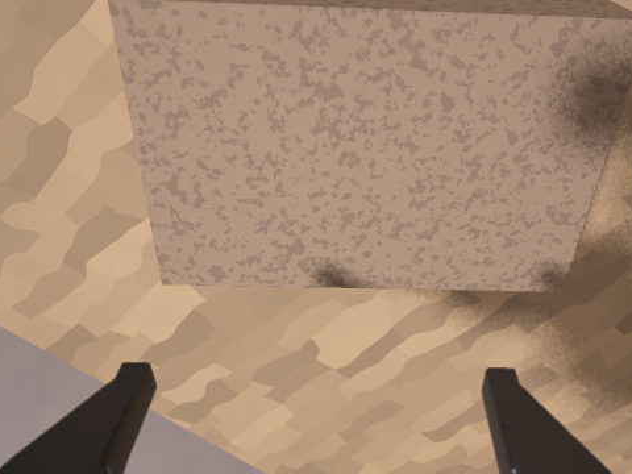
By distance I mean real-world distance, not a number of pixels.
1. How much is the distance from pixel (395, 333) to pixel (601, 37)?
24.5cm.
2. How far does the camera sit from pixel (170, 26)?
18cm.
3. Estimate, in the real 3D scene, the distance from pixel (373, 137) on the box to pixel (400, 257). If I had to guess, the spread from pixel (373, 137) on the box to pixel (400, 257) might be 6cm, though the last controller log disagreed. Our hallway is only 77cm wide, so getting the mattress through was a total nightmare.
5.6cm.
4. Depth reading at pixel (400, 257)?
22.8cm.
